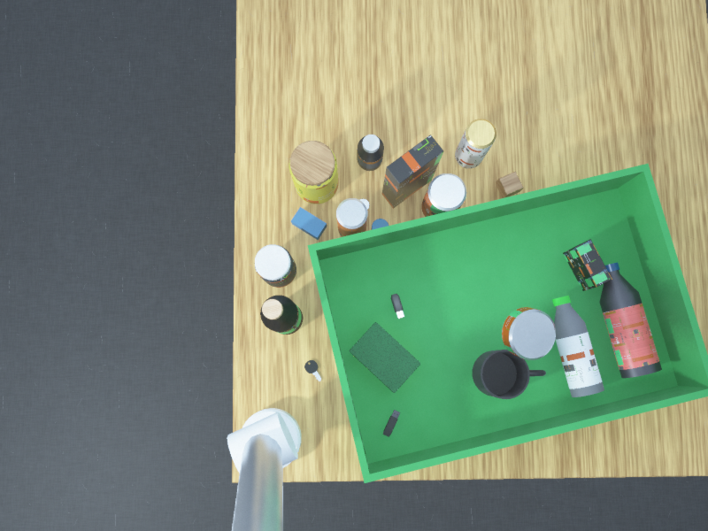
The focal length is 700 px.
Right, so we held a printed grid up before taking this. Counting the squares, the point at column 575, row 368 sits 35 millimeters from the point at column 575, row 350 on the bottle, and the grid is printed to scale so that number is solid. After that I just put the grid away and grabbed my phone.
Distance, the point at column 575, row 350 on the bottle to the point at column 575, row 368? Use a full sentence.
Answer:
From the point at column 575, row 350 on the bottle to the point at column 575, row 368 it is 35 millimeters.
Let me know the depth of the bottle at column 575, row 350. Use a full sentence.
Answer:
Along the camera's viewing axis, the bottle at column 575, row 350 is 1382 millimeters out.
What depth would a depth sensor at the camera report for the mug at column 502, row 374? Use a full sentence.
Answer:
Relative to the camera, the mug at column 502, row 374 sits at a depth of 1434 millimeters.
